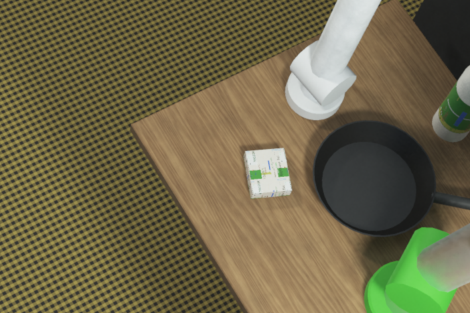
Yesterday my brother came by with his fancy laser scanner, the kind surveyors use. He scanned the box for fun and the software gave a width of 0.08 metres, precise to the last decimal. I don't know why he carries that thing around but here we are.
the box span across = 0.08 metres
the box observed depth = 2.07 metres
